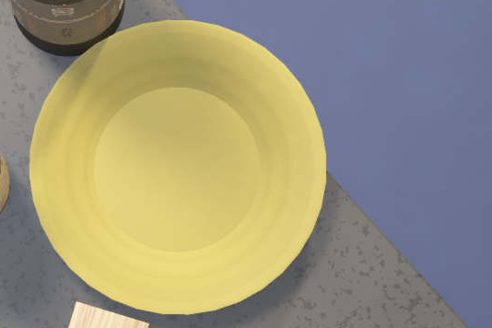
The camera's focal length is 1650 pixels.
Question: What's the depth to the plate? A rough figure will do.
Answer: Around 109 centimeters.

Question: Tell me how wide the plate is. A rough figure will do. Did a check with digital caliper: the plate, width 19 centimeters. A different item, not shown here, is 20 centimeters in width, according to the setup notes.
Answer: 19 centimeters.

